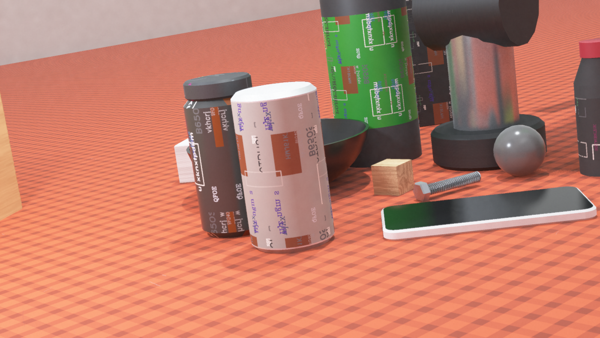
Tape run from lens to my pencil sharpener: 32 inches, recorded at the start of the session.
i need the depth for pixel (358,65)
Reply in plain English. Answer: I'd estimate 38.8 inches.
